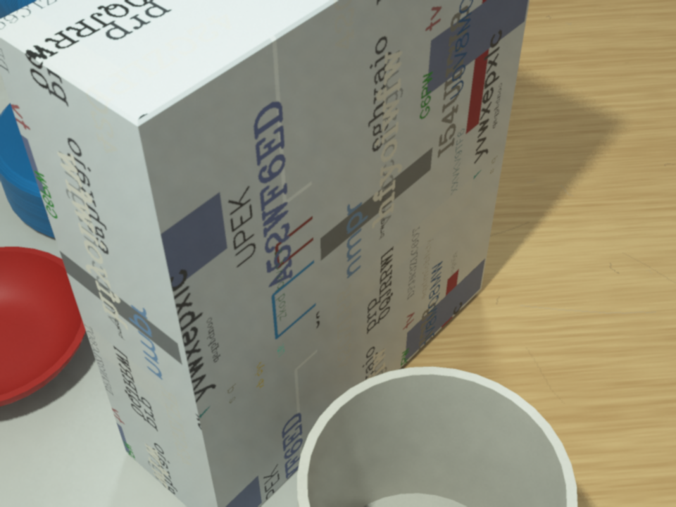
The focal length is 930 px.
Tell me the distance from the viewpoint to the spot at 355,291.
32.8cm
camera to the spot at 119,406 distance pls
34.1cm
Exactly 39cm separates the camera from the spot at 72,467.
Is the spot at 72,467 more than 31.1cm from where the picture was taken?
Yep
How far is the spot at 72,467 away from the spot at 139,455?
3.2cm
